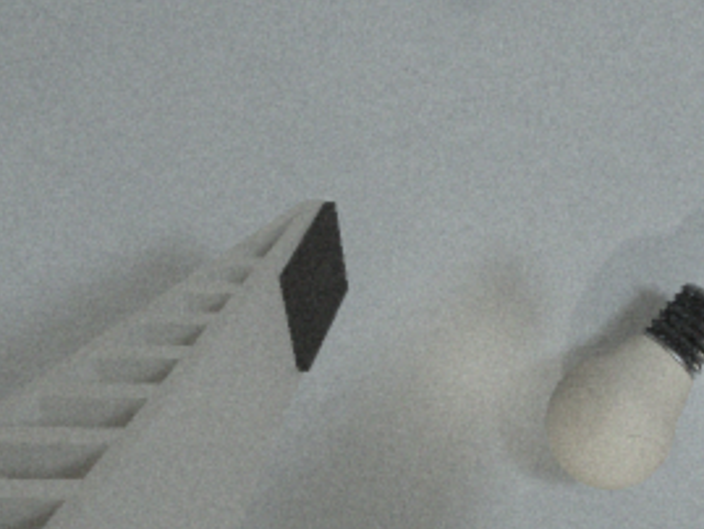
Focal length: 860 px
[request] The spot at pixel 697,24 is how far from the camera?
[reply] 21.2 centimeters
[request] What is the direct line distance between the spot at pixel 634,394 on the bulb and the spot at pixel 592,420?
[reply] 1 centimeter
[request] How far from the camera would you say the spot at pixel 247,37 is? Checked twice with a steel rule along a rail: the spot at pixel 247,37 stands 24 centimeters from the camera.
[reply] 24 centimeters
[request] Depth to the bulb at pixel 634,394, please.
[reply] 19 centimeters
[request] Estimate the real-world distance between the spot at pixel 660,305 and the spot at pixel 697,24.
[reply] 8.2 centimeters
